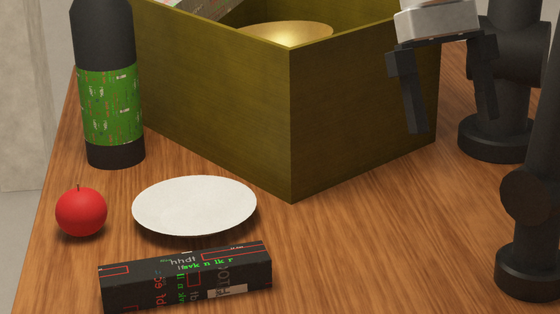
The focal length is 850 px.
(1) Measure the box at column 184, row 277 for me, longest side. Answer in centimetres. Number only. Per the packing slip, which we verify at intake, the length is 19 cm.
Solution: 19
